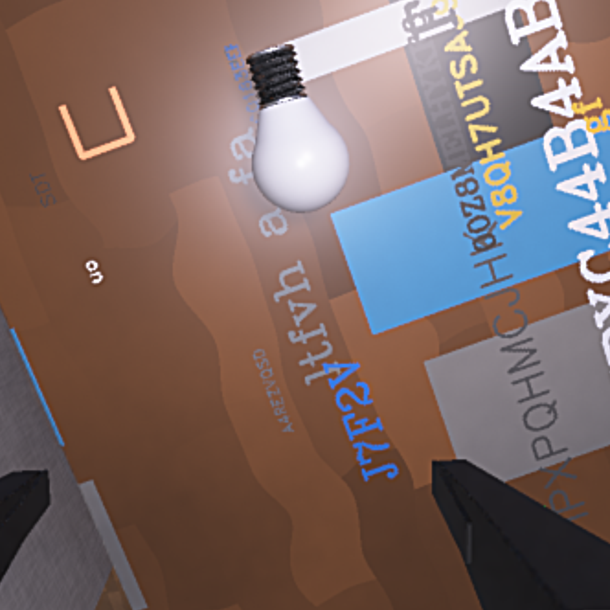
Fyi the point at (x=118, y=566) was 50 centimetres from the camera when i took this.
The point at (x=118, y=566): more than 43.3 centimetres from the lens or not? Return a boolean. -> true
